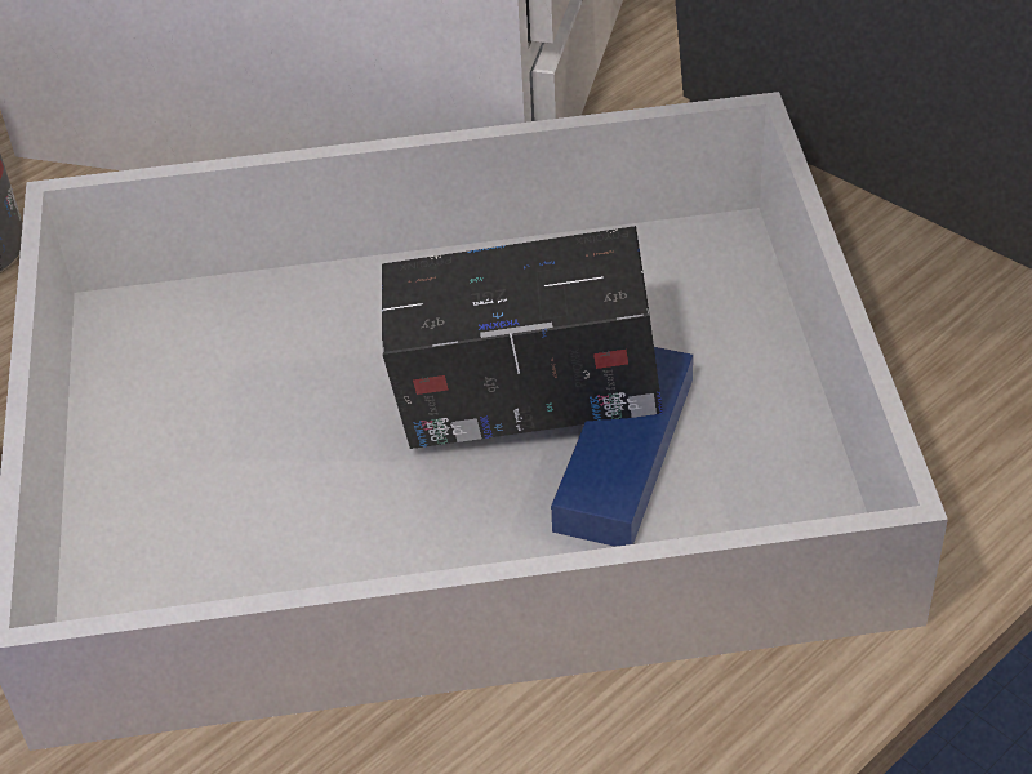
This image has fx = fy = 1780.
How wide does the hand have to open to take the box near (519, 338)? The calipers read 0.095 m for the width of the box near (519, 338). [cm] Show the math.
Actual span ≈ 9.5 cm (your figure)
No estimate is needed, so the answer is 9.5 cm.
